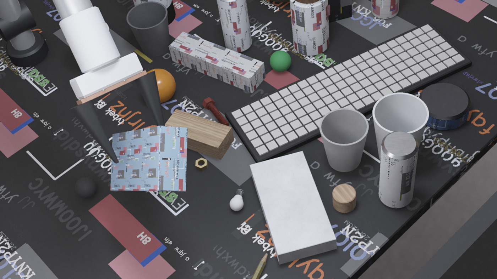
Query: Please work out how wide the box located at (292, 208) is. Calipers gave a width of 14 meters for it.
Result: Roughly 0.092 meters. The 14 meters figure must have the wrong number or unit.
